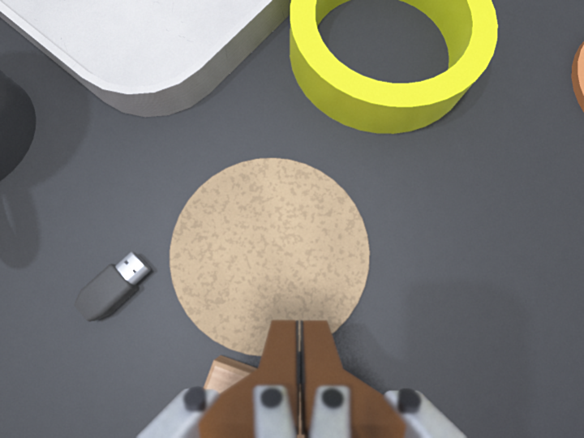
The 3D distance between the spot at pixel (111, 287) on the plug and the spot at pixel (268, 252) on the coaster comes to 67 mm.
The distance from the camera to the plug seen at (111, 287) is 140 mm.
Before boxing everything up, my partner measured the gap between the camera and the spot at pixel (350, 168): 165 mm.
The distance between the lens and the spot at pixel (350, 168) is 165 mm.
